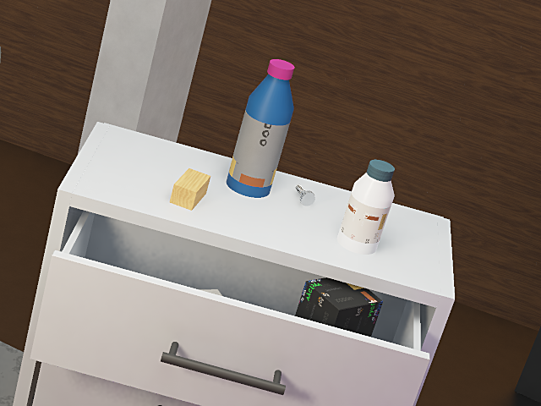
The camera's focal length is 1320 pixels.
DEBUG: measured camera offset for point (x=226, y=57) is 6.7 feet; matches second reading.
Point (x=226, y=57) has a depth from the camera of 6.7 feet.
